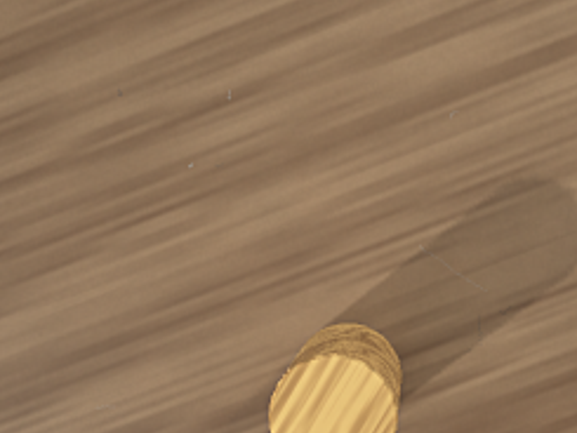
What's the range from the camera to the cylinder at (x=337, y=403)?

182 millimetres

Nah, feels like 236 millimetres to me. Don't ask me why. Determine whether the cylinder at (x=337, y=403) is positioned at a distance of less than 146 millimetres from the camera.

no

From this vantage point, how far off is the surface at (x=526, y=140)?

211 millimetres

